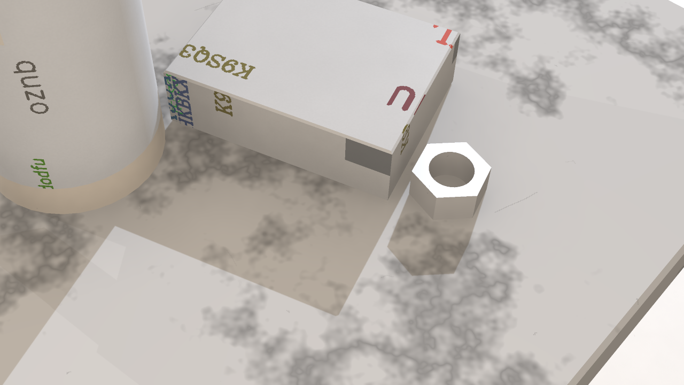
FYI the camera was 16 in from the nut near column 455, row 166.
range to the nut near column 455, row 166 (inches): 16
